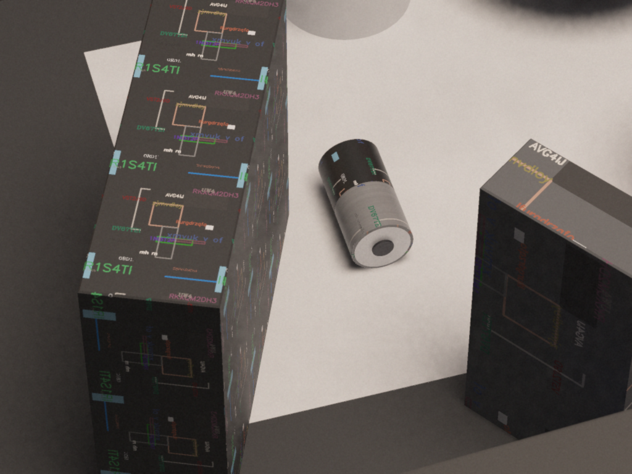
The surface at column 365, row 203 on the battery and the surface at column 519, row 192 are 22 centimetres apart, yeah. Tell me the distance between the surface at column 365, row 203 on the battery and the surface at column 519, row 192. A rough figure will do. I'll go with the given 22 centimetres.
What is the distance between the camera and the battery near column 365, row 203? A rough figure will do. 161 centimetres.
